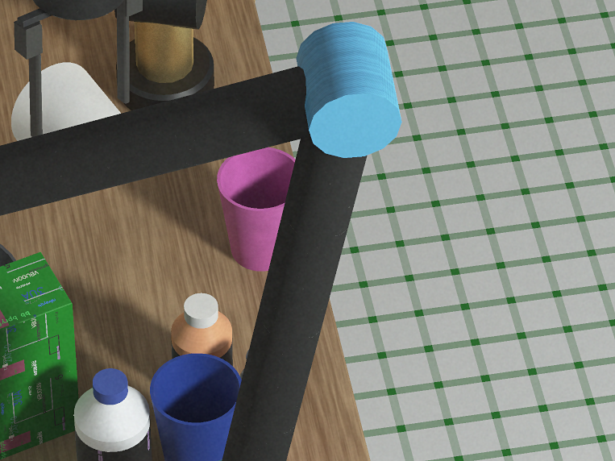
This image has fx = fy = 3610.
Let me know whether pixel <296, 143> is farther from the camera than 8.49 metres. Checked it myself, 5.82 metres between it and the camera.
no

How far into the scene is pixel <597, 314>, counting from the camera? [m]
about 5.58 metres

